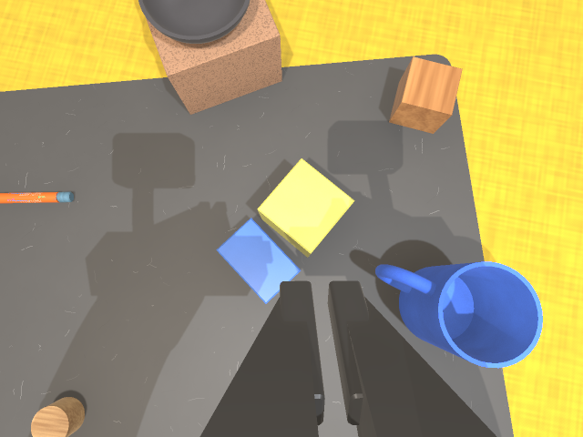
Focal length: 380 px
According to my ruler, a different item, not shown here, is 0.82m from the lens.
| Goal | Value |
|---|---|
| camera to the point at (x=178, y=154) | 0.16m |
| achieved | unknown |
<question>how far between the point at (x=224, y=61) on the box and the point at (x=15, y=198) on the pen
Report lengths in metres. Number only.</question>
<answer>0.23</answer>
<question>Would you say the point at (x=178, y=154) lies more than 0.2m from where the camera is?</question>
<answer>Yes</answer>
